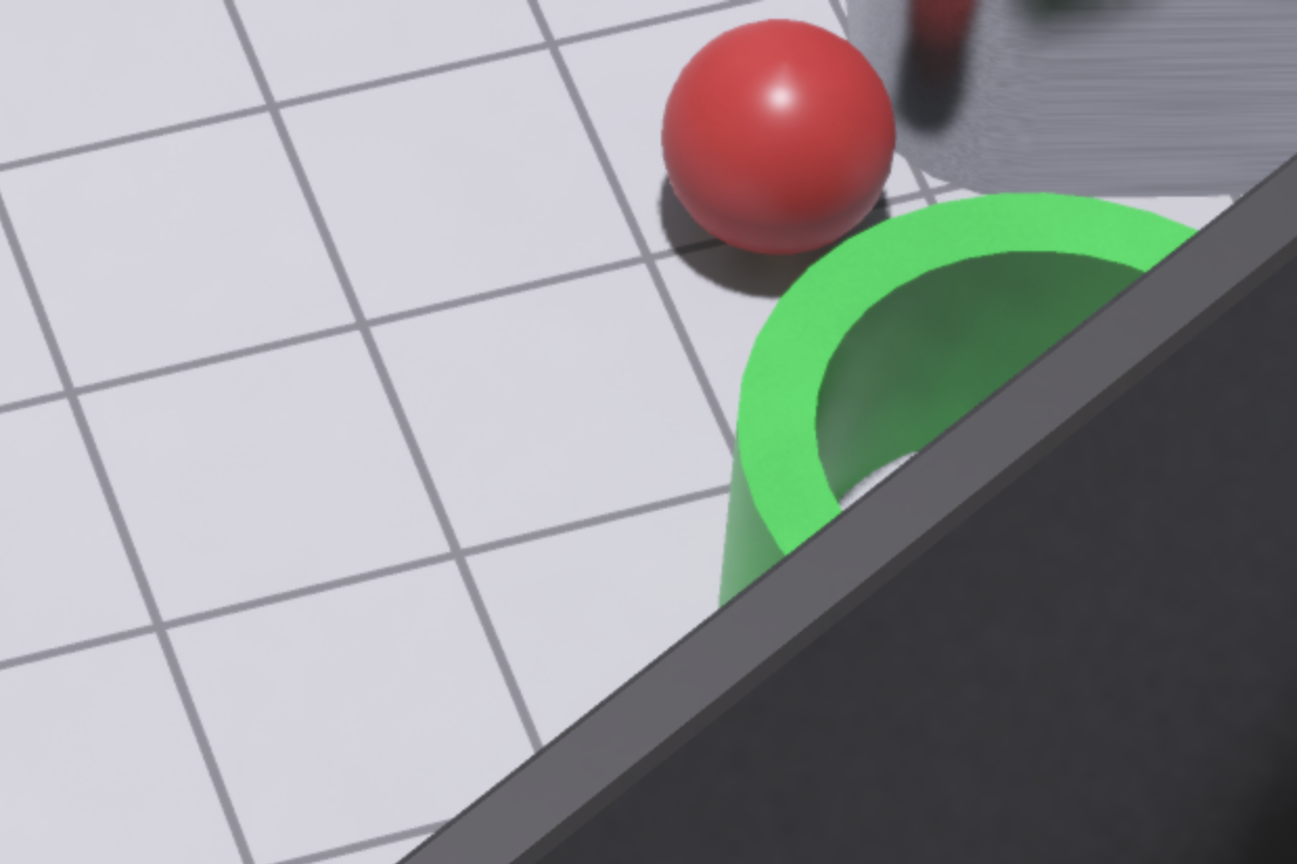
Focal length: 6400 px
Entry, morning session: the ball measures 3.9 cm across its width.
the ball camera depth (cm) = 106.6
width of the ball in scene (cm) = 3.9
